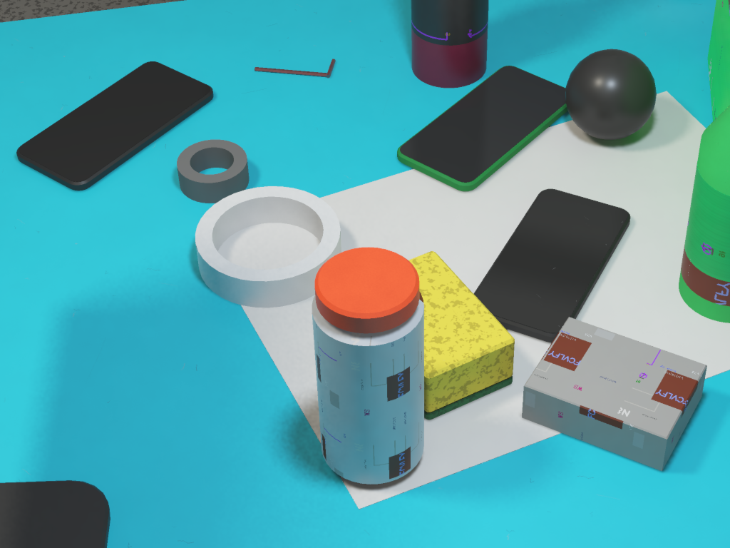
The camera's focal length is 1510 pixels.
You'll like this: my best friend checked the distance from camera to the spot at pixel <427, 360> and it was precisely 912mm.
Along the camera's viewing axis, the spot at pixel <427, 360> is 912mm out.
